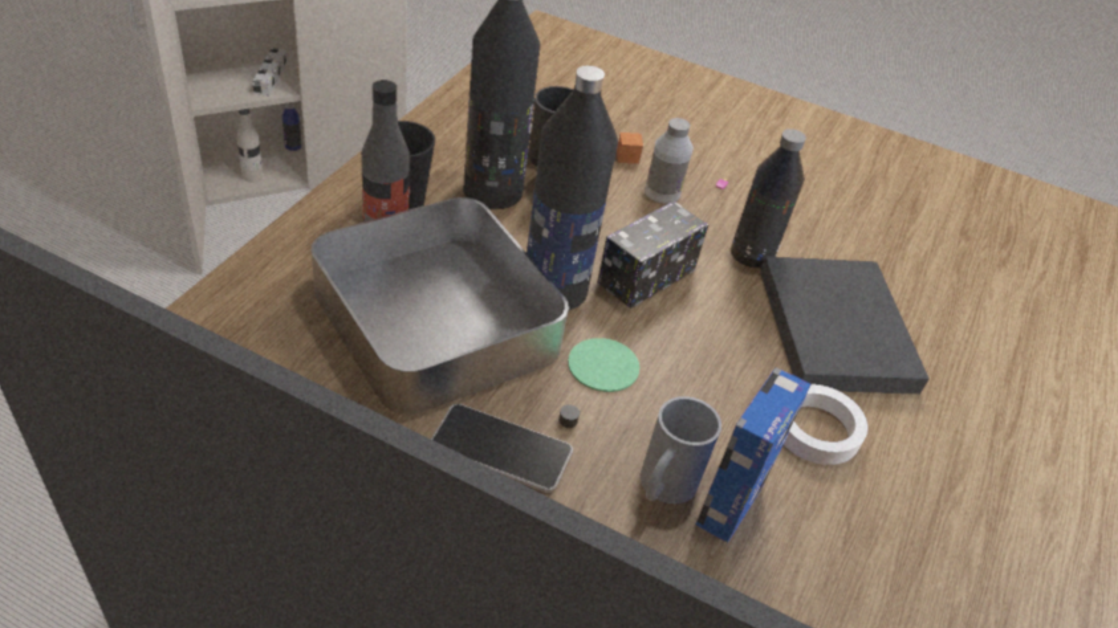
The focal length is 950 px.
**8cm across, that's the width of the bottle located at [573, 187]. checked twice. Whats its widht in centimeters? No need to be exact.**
8cm

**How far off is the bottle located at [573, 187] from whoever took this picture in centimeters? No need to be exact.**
105cm

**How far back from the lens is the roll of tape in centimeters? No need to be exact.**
104cm

